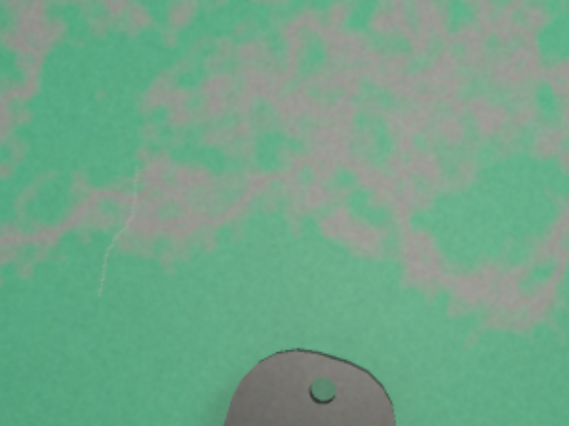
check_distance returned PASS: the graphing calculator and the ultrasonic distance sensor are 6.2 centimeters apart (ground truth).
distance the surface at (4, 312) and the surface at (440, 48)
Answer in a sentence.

The distance is about 7.7 centimeters.

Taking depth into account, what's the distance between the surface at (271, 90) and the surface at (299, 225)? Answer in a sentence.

It comes to 2.1 centimeters.

